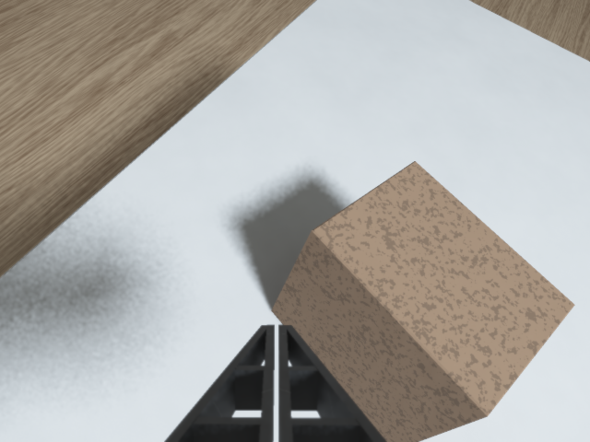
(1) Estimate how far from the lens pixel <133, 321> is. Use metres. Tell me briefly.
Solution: Maybe 0.278 metres.
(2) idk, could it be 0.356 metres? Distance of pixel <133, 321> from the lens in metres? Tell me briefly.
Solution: Depth: 0.278 metres.
